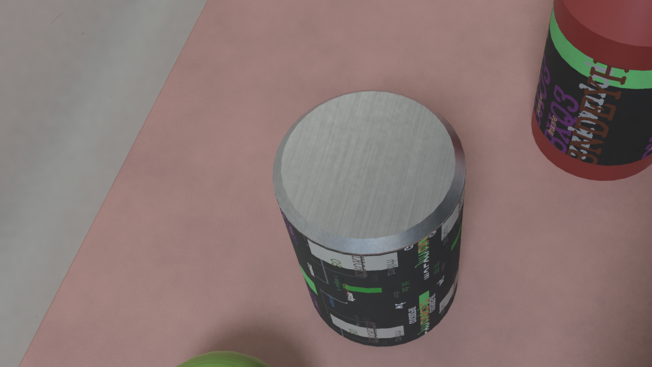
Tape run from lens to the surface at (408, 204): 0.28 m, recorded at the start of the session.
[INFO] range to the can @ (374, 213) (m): 0.28
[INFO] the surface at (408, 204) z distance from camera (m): 0.28
